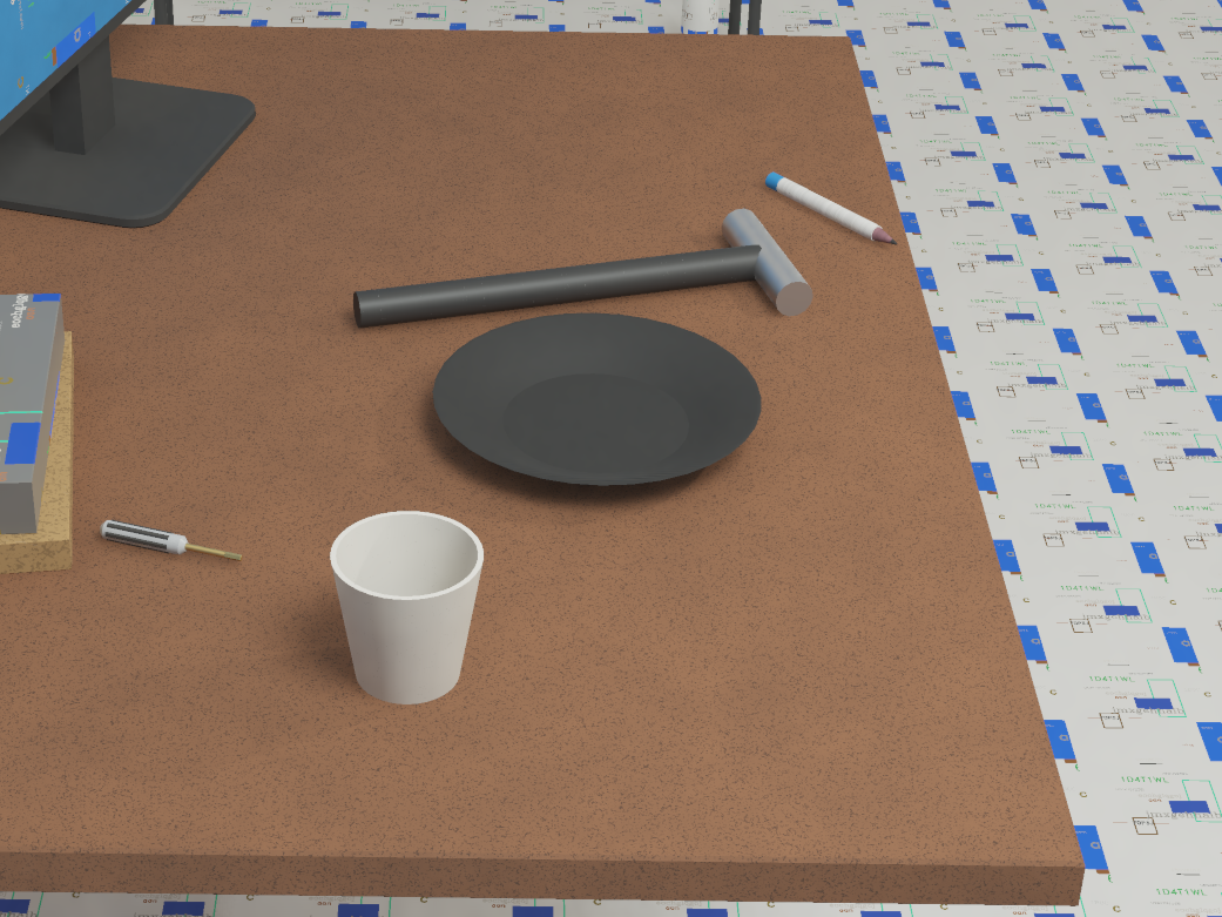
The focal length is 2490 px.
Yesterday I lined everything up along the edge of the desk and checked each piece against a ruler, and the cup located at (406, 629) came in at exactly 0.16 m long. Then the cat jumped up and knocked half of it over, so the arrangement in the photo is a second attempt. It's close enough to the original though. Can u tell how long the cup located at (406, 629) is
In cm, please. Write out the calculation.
True span = 16.0 cm (given)
So the length is 16.0 cm.
